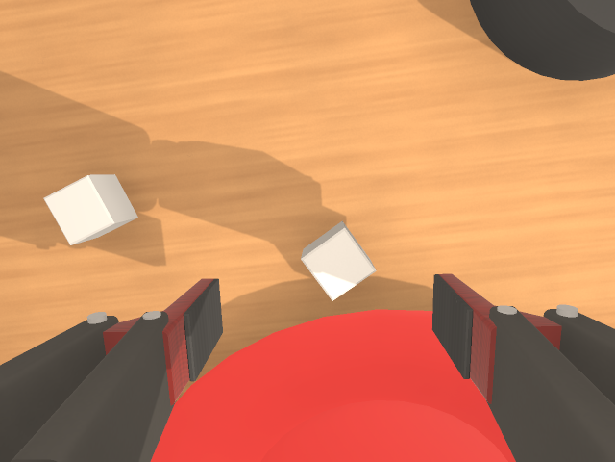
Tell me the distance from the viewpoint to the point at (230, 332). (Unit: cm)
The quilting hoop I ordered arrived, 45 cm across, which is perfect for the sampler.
Maybe 19.3 cm.
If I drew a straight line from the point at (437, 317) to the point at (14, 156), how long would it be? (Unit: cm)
Around 20.4 cm, point to point.
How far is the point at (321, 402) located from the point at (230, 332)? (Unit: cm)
Somewhere around 5.8 cm.
